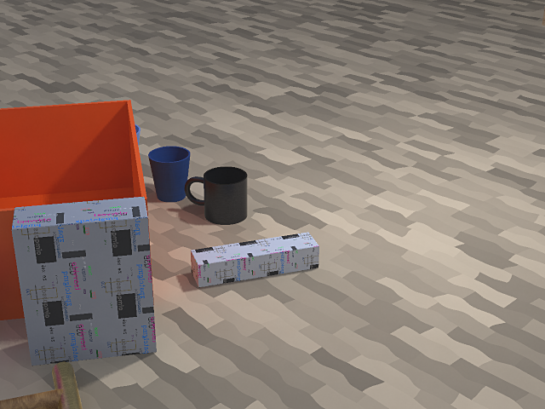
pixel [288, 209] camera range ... 1.49 metres.
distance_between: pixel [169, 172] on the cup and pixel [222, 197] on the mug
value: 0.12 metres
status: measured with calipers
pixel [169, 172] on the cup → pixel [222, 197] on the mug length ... 0.12 metres.
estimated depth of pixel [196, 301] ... 1.2 metres.
